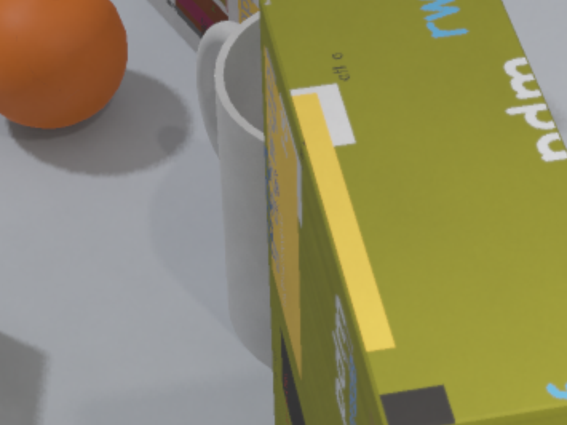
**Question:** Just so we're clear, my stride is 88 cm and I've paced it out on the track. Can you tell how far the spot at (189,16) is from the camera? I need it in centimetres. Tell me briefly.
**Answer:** That's 83.9 cm.

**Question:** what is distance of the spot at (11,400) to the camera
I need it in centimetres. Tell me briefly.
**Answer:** I'd say 71 cm.

